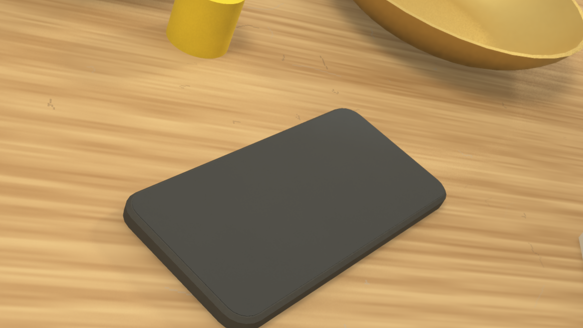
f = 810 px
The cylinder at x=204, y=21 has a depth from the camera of 38.3 centimeters.
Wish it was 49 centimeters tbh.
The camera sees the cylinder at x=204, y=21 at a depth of 38.3 centimeters.
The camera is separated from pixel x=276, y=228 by 31.2 centimeters.
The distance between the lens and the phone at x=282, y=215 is 31.9 centimeters.
